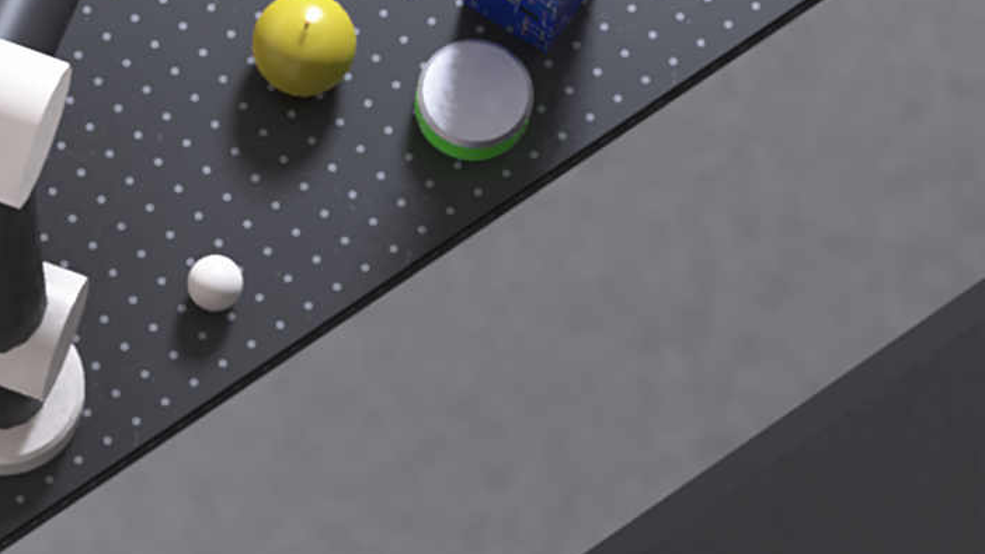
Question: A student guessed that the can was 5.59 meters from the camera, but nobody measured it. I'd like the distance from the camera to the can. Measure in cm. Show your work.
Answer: Actual span ≈ 8.4 cm
Opposite edges: (417, 88), (530, 111)
Span in pixels = √((530 − 417)² + (111 − 88)²) = 115 px
Focal length ≈ 5370 px
Distance = focal length × actual span ÷ span in pixels = 5370 × 8.4 ÷ 115 = 392.2 cm
